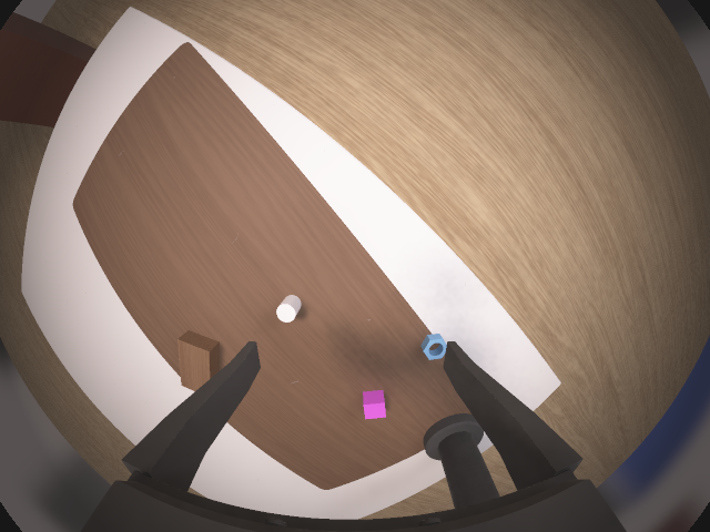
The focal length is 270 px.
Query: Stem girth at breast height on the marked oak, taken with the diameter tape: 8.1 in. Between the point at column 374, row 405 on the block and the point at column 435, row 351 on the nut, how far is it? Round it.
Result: Straight line: 4 in.
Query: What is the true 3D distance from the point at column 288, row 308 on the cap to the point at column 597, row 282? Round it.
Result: I get 56 in.
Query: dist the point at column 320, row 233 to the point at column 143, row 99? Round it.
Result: 12 in
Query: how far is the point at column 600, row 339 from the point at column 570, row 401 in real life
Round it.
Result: About 17 in, straight-line.
